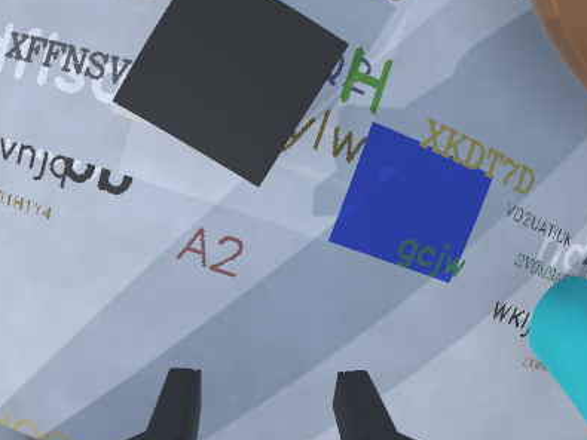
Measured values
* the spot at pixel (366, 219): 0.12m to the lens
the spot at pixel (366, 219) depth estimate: 0.12m
